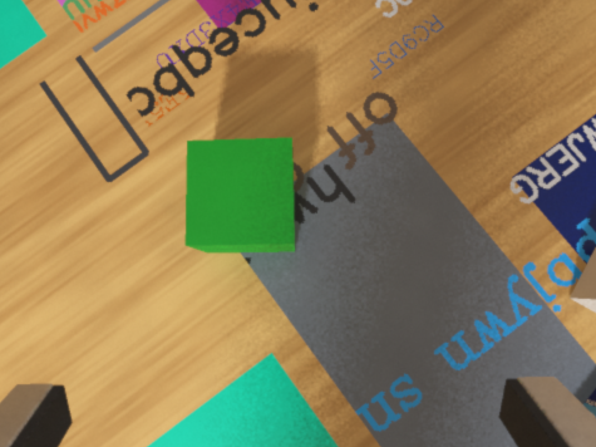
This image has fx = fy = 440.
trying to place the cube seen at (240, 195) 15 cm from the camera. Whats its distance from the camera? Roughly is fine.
17 cm
